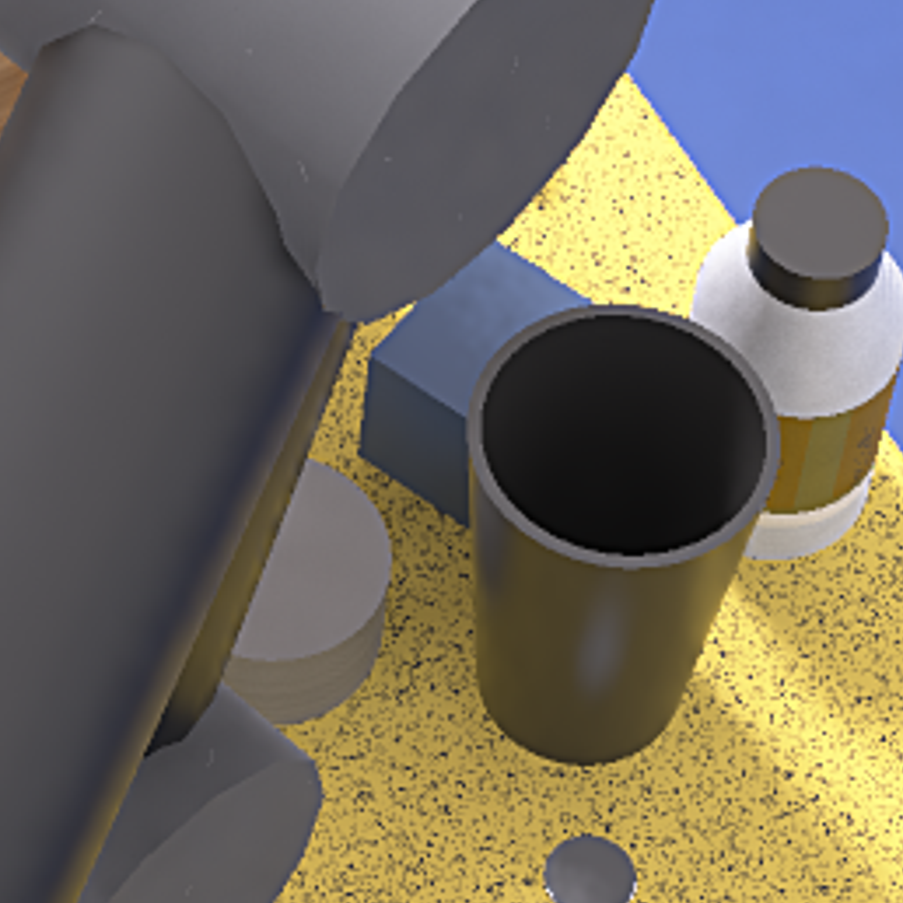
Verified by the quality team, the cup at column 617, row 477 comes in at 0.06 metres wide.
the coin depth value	1.32 metres
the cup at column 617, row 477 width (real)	0.06 metres
